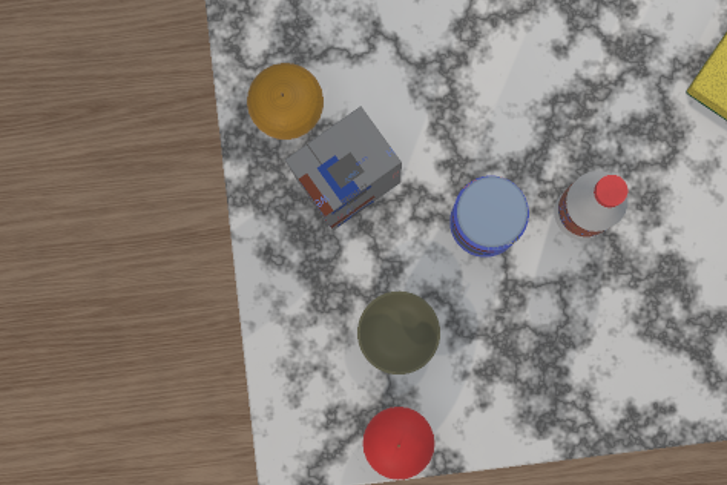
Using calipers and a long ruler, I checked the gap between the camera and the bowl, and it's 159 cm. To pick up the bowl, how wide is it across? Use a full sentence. The true width of the bowl is 9 cm.
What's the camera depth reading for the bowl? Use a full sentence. The depth of the bowl is 159 cm.
